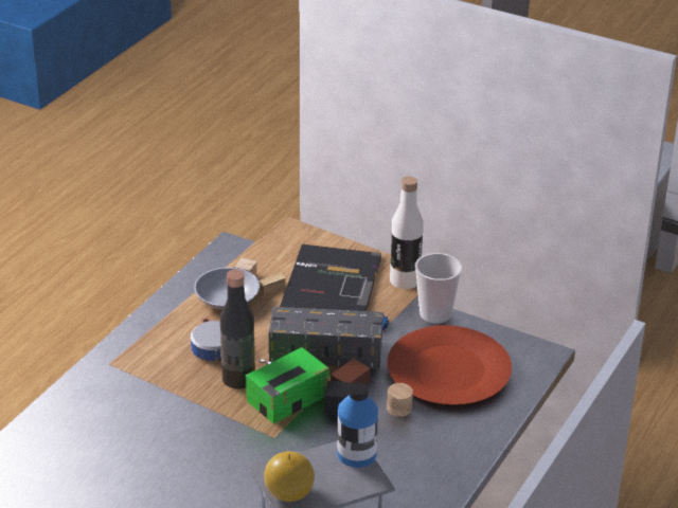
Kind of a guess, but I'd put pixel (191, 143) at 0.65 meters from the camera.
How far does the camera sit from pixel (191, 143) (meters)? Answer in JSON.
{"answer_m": 5.21}

